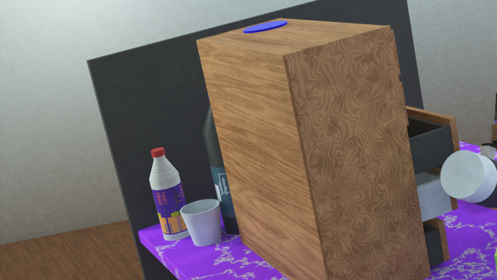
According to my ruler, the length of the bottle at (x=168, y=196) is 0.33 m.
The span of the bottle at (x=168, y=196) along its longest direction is 0.33 m.
